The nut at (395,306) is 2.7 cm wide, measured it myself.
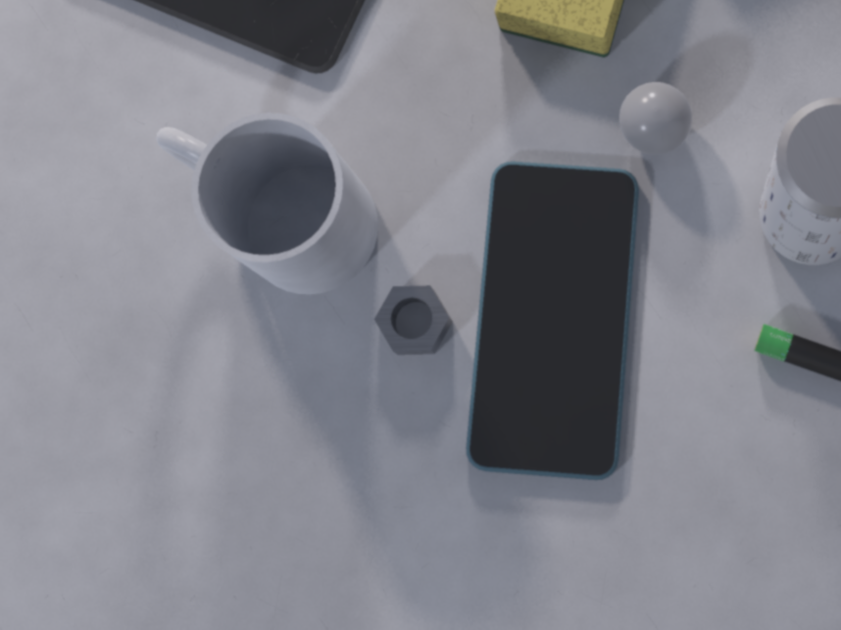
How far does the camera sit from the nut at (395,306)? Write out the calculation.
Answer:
Physical size = 2.7 cm (as stated)
Edge pixels: (384, 337), (441, 303)
Size in the image = sqrt((441 - 384)^2 + (337 - 303)^2) = 66 px
Focal length ≈ 1740 px
Distance = focal length * physical size / size in the image = 1740 * 2.7 / 66 = 71.2 cm
